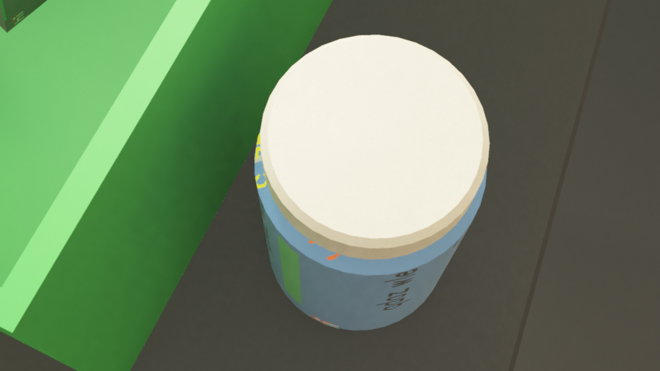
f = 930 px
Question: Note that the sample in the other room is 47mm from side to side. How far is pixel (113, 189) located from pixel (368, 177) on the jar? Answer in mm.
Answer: 63mm

